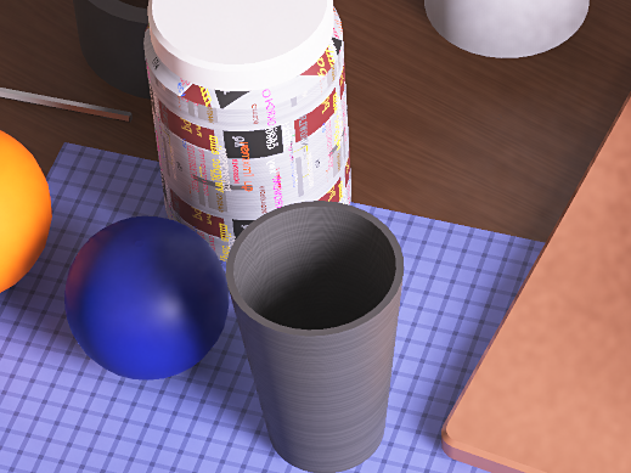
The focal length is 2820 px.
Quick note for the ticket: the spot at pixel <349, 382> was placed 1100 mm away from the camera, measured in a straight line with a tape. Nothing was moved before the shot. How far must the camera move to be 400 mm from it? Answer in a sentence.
That comes to 700 mm.
